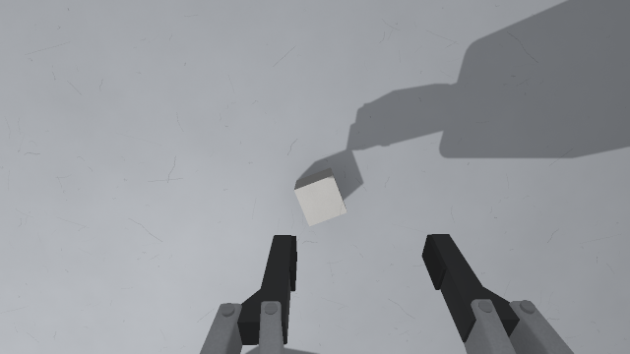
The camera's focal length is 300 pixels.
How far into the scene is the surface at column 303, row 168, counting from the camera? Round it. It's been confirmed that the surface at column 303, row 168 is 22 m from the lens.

About 22 cm, going by the photo. Is 22 m a typo?

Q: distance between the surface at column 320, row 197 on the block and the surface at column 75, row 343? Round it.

~24 cm

